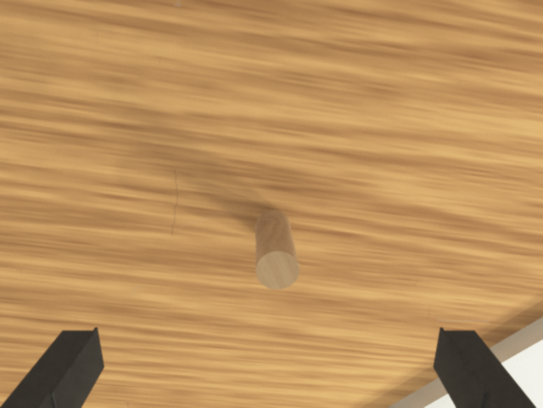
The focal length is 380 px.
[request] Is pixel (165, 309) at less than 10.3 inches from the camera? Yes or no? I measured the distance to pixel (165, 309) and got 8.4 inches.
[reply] Yes.
